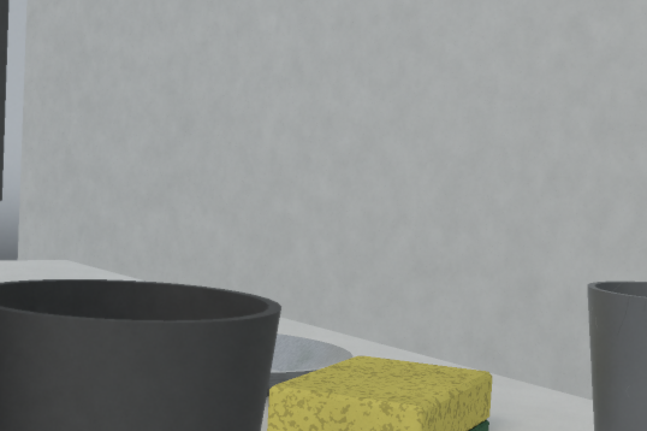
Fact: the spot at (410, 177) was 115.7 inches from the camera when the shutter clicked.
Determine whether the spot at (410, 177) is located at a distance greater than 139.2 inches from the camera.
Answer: Nope
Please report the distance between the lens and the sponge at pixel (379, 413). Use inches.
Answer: 18.1
